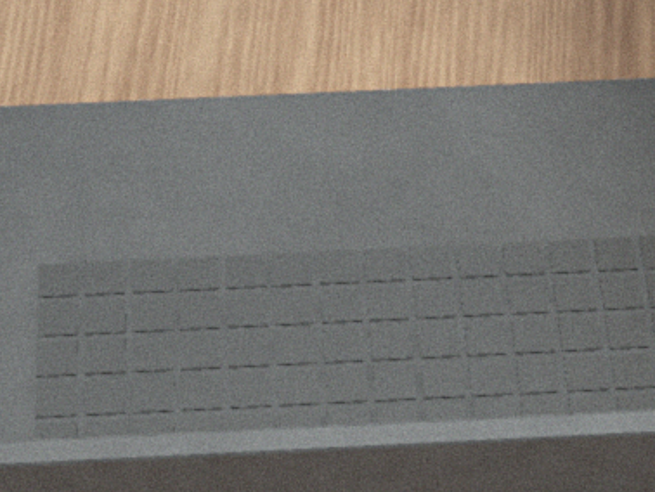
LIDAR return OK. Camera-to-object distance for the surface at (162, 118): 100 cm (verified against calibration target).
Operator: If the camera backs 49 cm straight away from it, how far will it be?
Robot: 149 cm
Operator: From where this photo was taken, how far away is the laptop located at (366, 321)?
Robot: 93.9 cm
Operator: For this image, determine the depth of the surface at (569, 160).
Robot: 98.6 cm
